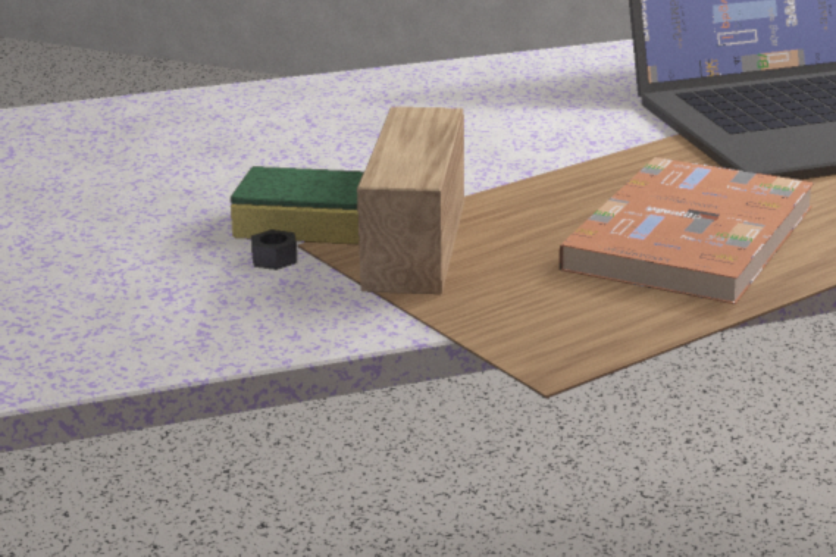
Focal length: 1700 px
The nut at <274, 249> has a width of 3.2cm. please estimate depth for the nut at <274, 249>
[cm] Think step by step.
True span: about 3.2 cm (your figure)
Edge pixels: (251, 249), (296, 249)
Apparent span = 296 - 251 = 45 px
Distance from the camera = focal length * true span / apparent span = 1700 * 3.2 / 45 = 120.9 cm
